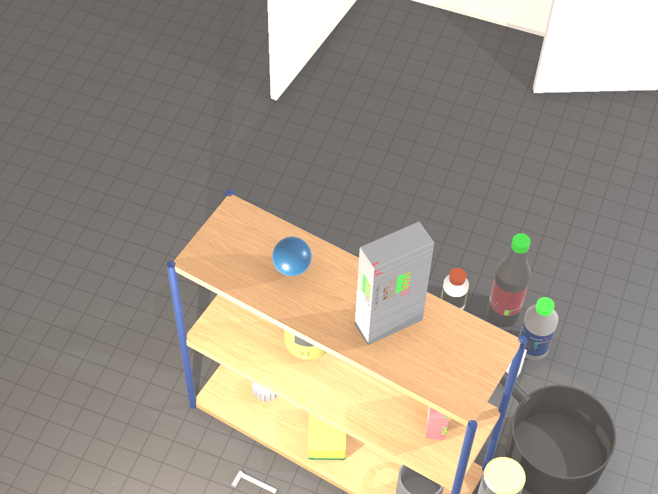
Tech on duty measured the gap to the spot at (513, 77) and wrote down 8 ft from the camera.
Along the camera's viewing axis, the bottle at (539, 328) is 7 ft out.
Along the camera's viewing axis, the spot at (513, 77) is 8 ft out.
